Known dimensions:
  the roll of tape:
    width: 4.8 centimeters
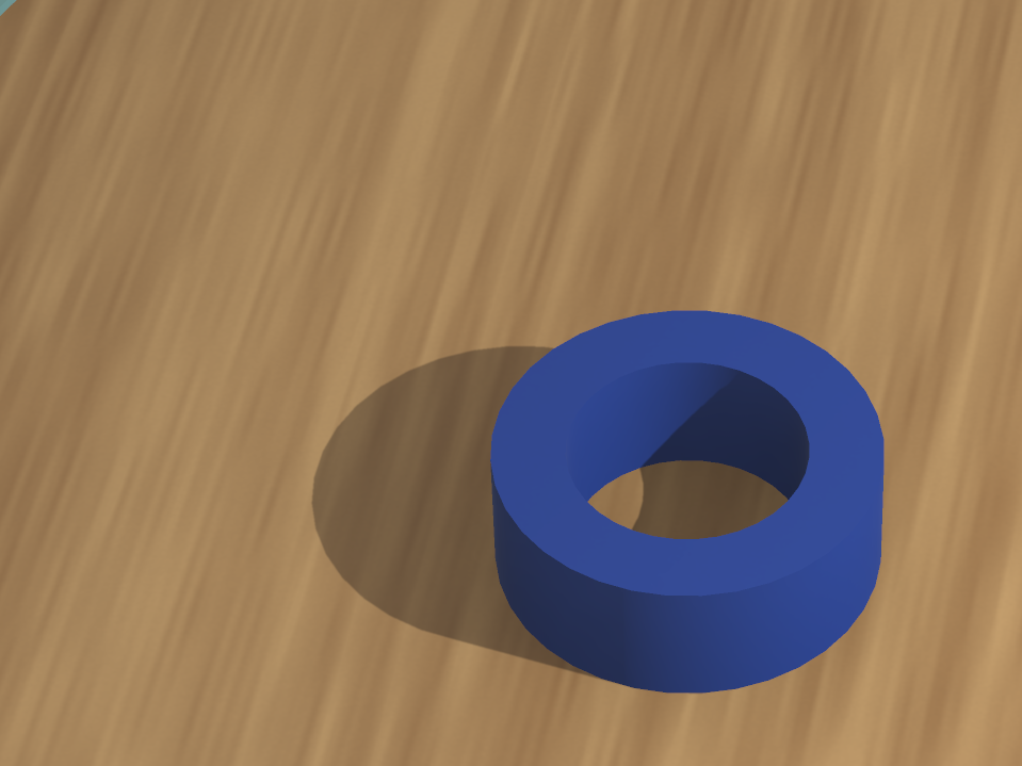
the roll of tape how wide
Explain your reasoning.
True size ≈ 4.8 cm (as stated)
Answer: 4.8 cm
